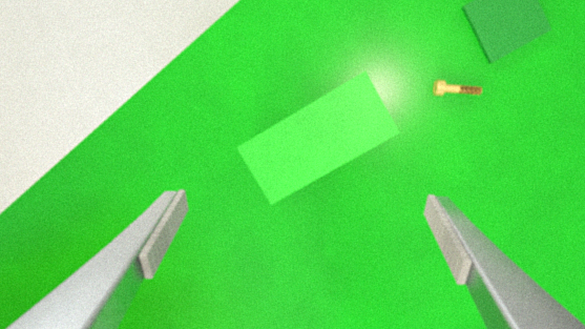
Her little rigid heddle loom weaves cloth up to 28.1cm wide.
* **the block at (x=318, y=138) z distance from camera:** 30.7cm.
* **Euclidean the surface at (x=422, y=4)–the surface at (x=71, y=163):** 40cm.
